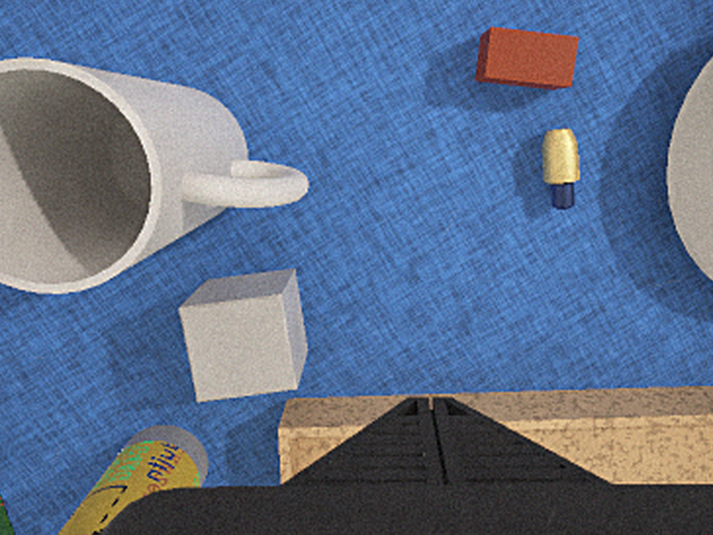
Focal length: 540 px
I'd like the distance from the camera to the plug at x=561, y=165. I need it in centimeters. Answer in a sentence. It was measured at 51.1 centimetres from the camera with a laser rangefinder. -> The plug at x=561, y=165 sits 51.1cm from the camera.
